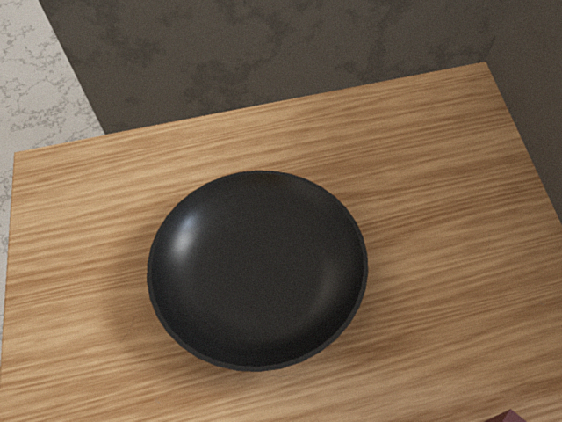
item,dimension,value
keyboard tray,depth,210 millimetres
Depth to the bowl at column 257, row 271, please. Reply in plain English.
It's about 333 millimetres away.

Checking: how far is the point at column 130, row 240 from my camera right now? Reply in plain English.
Maybe 352 millimetres.

